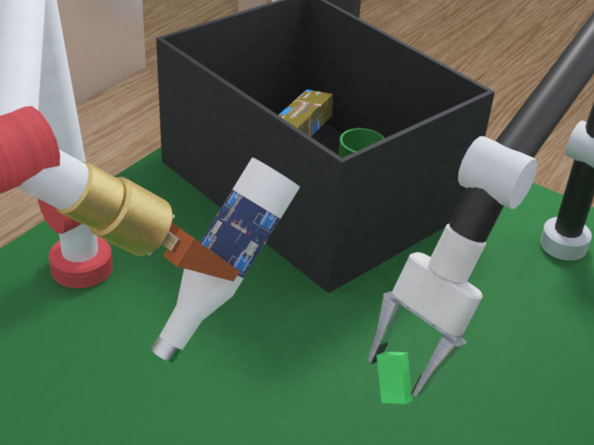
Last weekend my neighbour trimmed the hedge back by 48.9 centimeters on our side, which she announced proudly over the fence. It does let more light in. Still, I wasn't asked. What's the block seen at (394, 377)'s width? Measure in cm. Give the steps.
Depth ≈ 100.2 cm
Opposite edges: (379, 379), (409, 376)
Size in pixels = √((409 − 379)² + (379 − 376)²) = 30 px
Focal length ≈ 920 px
True size = depth × size in pixels / focal length = 100.2 × 30 / 920 = 3.3 cm
